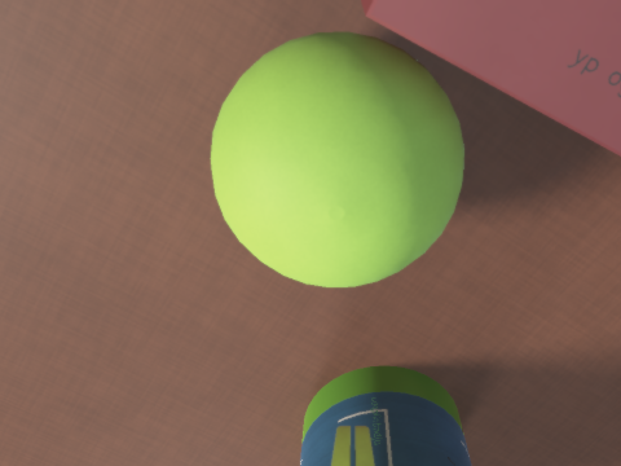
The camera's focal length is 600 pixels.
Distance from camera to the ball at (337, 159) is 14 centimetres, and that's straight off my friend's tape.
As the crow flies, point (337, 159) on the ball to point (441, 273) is 10.8 centimetres.
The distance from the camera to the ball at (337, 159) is 14 centimetres.
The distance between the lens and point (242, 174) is 15 centimetres.
